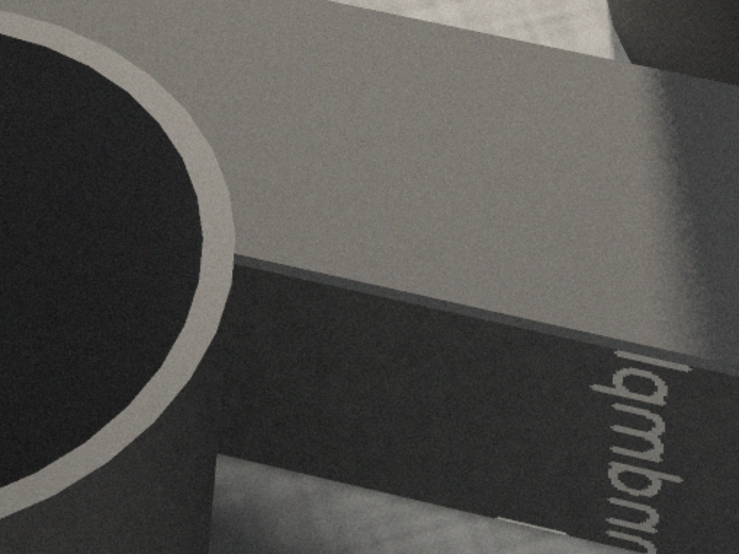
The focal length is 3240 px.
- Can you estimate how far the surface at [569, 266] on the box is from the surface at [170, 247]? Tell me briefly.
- ~0.059 m
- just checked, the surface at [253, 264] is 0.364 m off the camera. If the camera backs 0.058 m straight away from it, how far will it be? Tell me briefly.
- It works out to 0.422 m.
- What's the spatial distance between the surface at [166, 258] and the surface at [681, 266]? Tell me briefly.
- I get 0.067 m.
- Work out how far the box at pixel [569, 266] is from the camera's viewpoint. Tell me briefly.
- The depth is 0.362 m.
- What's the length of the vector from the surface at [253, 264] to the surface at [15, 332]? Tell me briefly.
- 0.03 m
